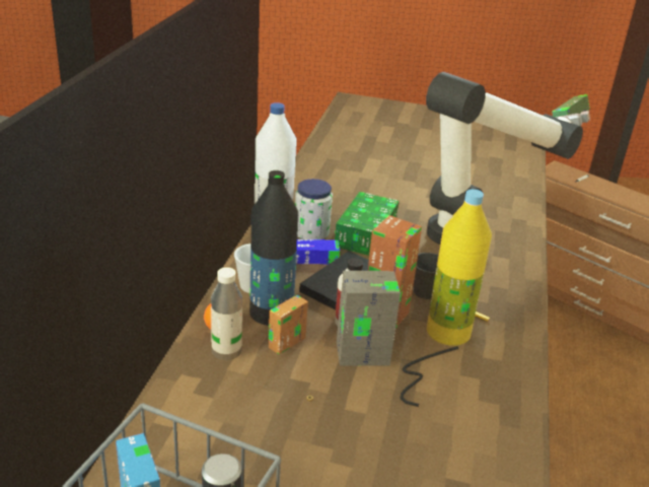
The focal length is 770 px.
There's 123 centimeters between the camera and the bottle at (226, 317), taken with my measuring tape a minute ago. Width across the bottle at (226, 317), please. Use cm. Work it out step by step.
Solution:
Depth ≈ 123.0 cm, as given
Edge pixels: (211, 314), (241, 314)
Size in the image = 241 − 211 = 30 px
True size = depth × size in the image ÷ focal length = 123.0 × 30 ÷ 770 = 4.8 cm
